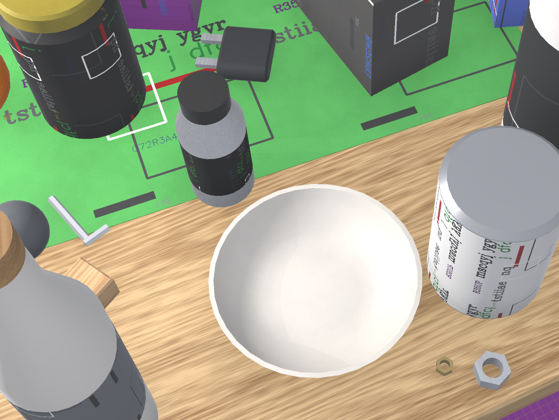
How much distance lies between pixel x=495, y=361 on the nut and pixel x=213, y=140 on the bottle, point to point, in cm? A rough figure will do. 21
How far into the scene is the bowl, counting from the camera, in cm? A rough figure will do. 61
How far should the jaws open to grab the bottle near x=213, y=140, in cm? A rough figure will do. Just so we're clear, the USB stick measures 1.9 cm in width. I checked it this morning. 4
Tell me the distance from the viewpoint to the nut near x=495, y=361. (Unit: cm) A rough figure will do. 58
